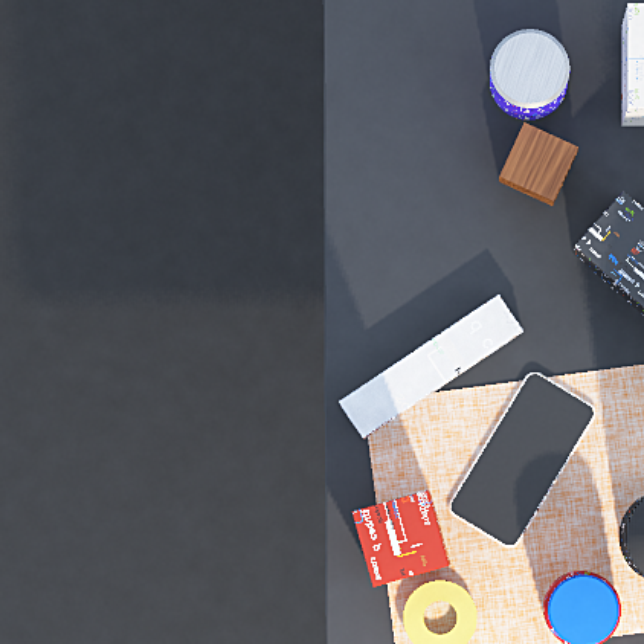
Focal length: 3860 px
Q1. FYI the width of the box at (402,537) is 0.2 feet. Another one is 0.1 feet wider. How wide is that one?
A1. 0.3 feet

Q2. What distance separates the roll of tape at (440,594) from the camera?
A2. 10.2 feet

